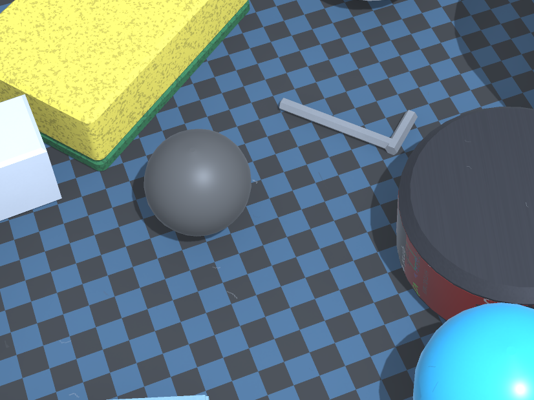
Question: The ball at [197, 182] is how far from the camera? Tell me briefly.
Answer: About 43.1 cm.

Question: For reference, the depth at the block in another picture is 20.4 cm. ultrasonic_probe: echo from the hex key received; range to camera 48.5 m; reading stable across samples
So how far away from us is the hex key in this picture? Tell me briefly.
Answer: 48.5 m can't be right. It looks like about 48.5 cm.

